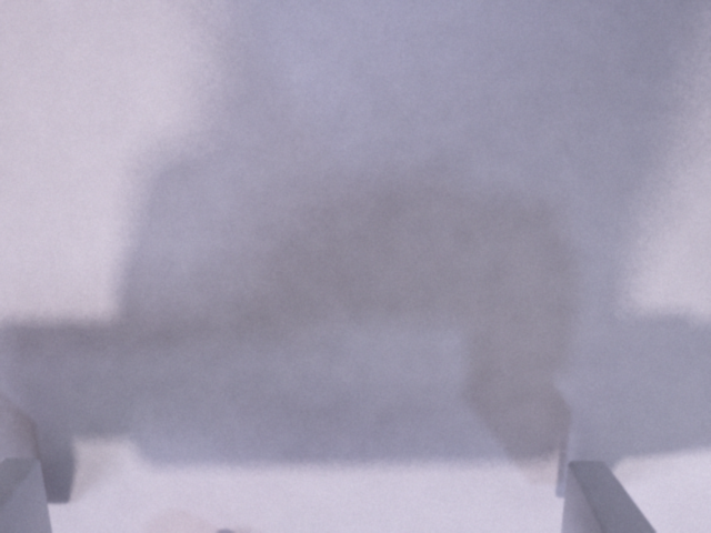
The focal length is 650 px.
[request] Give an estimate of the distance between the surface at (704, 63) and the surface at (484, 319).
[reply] 5.1 cm
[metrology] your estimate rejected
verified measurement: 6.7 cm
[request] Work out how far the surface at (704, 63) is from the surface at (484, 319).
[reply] 6.7 cm
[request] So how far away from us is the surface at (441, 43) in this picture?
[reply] 12.6 cm
